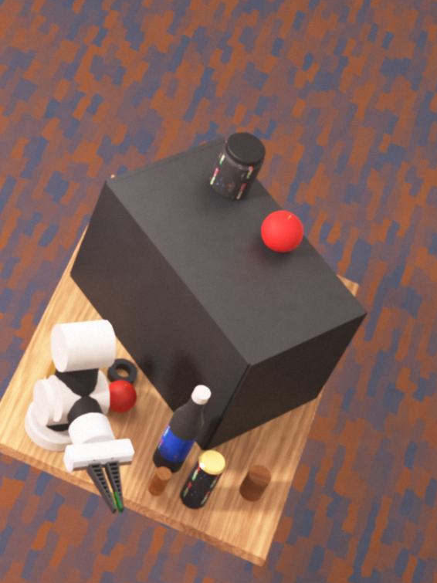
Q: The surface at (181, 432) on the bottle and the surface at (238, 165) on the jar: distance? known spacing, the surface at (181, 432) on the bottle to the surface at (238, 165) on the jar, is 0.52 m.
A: 0.52 m.
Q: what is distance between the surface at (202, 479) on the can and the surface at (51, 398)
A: 0.31 m.
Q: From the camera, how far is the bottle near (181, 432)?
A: 3.44 m.
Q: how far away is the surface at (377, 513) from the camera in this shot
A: 4.58 m.
